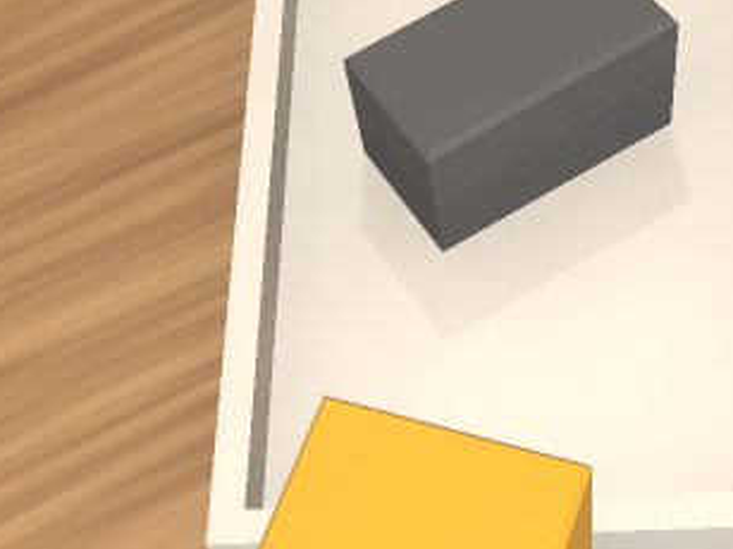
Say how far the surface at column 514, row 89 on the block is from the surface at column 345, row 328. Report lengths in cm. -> 5.6
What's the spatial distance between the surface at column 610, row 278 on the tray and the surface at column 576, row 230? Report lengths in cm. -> 1.3
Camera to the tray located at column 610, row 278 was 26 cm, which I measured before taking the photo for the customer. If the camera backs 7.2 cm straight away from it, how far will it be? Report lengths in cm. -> 33.2
